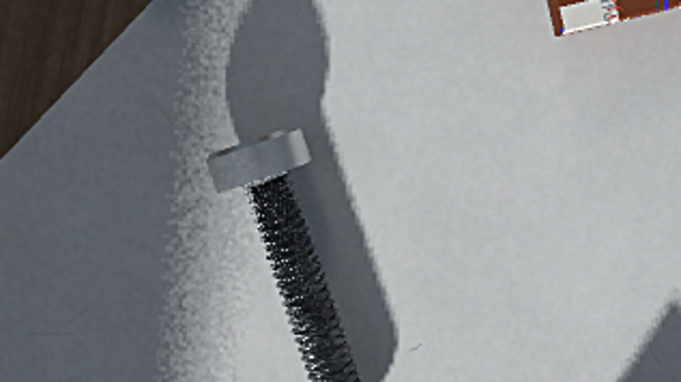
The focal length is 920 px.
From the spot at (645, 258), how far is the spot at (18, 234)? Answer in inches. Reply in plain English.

The distance from the spot at (645, 258) to the spot at (18, 234) is 8 in.

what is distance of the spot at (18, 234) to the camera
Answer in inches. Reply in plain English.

The spot at (18, 234) sits 12.3 in from the camera.

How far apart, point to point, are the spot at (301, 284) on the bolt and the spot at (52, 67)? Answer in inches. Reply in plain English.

In the real scene, the spot at (301, 284) on the bolt and the spot at (52, 67) are separated by 4.3 in, point to point.

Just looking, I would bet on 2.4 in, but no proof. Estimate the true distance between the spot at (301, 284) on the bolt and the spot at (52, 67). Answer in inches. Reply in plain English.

In the real scene, the spot at (301, 284) on the bolt and the spot at (52, 67) are separated by 4.3 in, point to point.

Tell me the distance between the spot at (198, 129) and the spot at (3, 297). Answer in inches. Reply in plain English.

Straight-line distance, the spot at (198, 129) to the spot at (3, 297): 3.4 in.

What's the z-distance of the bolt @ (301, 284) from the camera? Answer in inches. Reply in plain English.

Relative to the camera, the bolt @ (301, 284) sits at a depth of 11.1 in.

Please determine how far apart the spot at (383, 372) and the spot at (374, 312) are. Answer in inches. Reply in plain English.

The 3D distance between the spot at (383, 372) and the spot at (374, 312) comes to 0.8 in.

